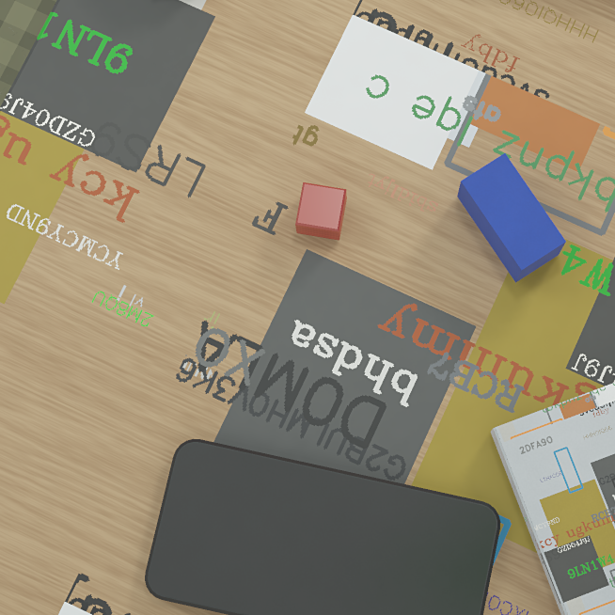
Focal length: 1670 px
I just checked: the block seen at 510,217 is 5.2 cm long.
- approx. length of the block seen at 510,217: 5.2 cm
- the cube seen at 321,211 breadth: 2.1 cm
